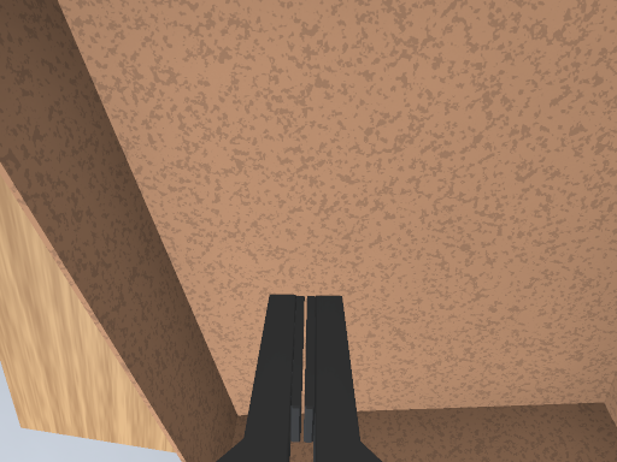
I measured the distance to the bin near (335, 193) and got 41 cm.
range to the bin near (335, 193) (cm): 41
